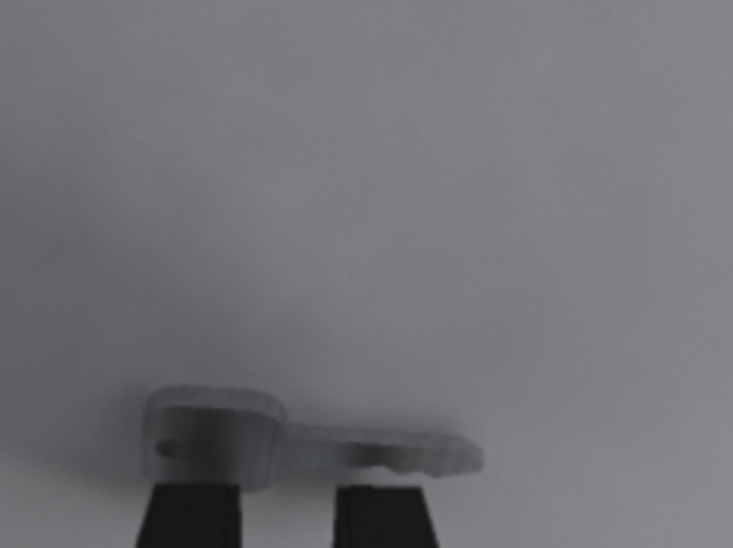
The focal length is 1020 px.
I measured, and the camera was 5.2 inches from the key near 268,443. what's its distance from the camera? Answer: 5.2 inches
